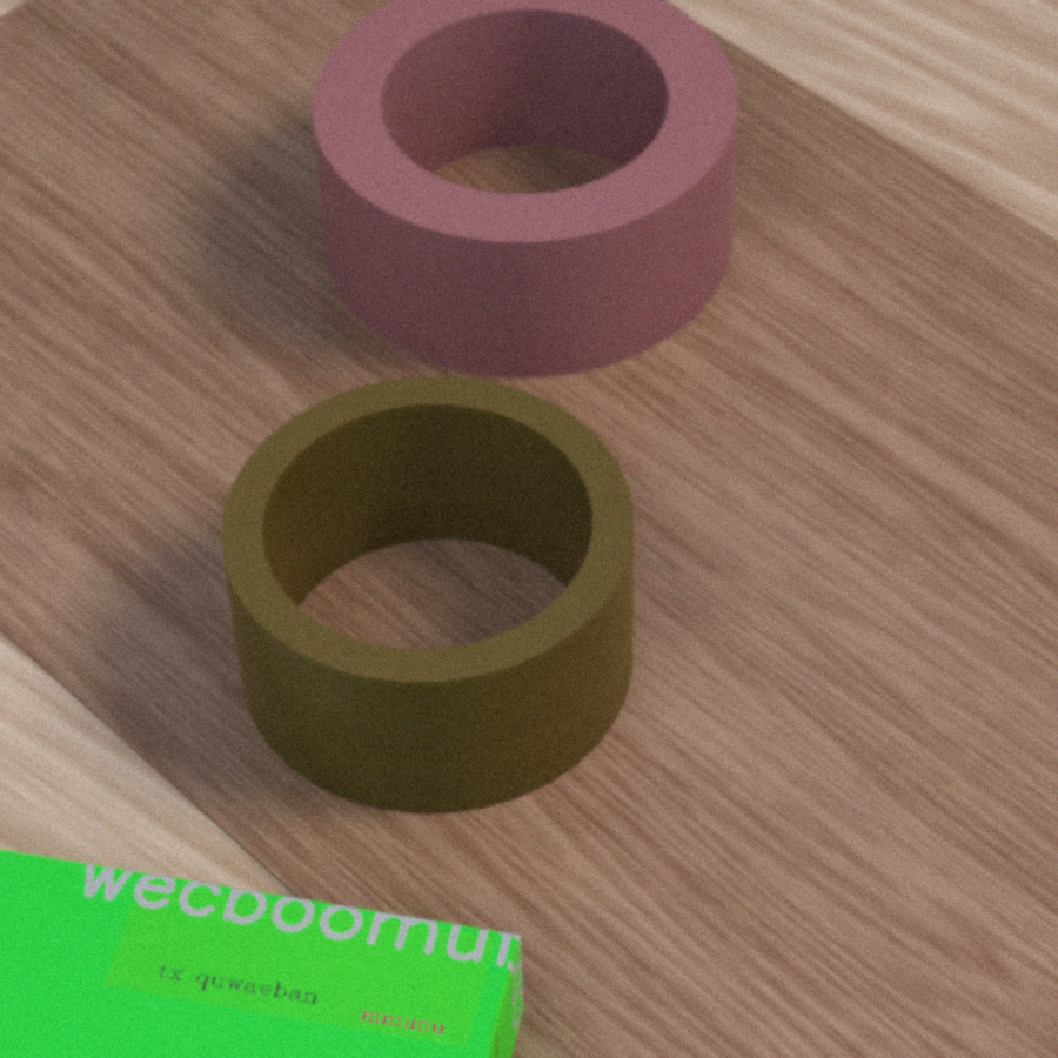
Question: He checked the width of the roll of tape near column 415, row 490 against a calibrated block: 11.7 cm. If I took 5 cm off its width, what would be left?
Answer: 6.7 cm

